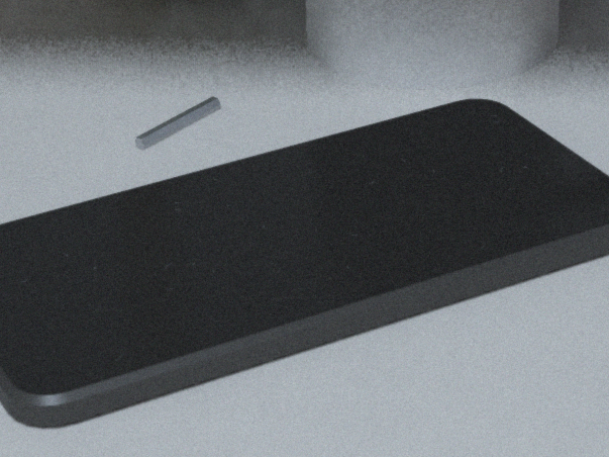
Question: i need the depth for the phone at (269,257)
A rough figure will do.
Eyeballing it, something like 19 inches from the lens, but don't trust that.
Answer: 17 inches.

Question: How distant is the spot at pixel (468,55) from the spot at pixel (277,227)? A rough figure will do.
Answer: 4 inches.

